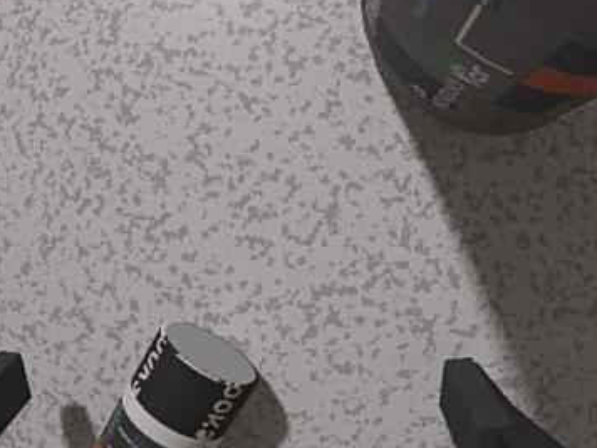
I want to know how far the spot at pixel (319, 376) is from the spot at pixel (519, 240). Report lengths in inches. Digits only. 2.4
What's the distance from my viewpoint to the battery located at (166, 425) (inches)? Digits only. 3.9
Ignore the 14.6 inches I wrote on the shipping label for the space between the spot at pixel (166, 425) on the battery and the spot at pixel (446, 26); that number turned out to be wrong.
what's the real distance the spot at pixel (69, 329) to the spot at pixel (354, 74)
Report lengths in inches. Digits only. 4.1
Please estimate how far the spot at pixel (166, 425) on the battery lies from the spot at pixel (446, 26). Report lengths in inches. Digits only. 3.7
